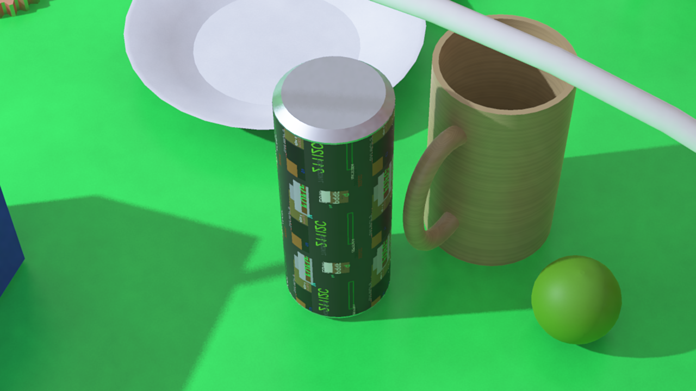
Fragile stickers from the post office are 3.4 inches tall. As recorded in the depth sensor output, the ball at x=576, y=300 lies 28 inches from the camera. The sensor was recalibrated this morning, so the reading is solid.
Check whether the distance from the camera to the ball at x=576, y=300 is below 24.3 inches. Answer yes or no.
no
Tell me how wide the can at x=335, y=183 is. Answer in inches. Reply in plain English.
In reality, the can at x=335, y=183 is 2.5 inches wide.
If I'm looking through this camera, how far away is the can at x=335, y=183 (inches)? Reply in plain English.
Seen from the camera, the can at x=335, y=183 lies at a depth of 26 inches.
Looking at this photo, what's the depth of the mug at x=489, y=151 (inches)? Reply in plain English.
The mug at x=489, y=151 sits 27.9 inches from the camera.
